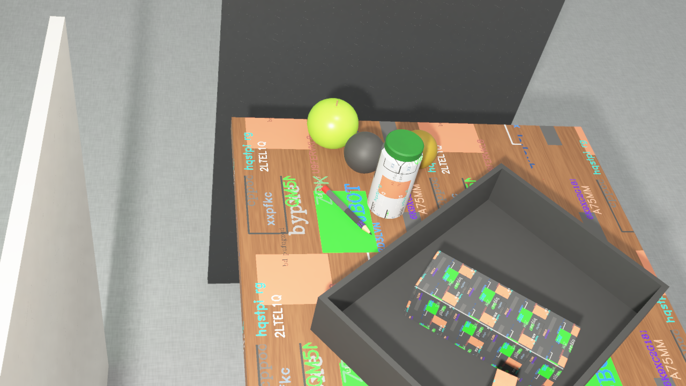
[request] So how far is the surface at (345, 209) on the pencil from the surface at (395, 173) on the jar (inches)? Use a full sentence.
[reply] Taking depth into account, the surface at (345, 209) on the pencil and the surface at (395, 173) on the jar are 4.3 in apart.
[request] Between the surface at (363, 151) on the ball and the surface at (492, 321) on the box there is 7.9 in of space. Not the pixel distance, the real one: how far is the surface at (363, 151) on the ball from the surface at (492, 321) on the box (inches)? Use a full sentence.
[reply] From the surface at (363, 151) on the ball to the surface at (492, 321) on the box it is 7.9 in.
